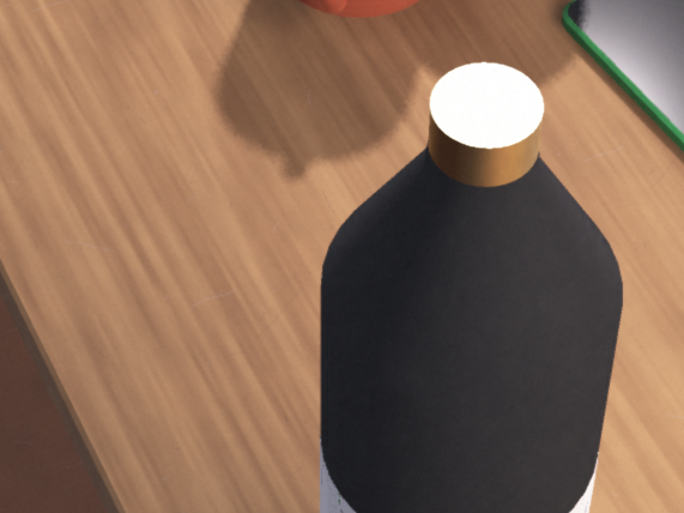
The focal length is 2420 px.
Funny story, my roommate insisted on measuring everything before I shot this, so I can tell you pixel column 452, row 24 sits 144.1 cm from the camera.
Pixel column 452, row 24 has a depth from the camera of 144.1 cm.
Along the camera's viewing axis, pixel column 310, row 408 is 126.9 cm out.
